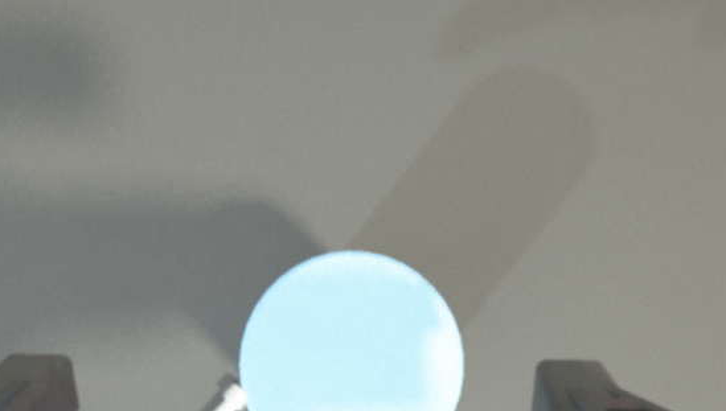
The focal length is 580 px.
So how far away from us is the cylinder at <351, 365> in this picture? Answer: ~12.3 cm
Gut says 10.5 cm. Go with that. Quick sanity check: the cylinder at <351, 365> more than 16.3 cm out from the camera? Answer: No
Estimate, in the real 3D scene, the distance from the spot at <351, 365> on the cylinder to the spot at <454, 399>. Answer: ~2.3 cm
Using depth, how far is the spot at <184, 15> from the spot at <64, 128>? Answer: ~6.3 cm
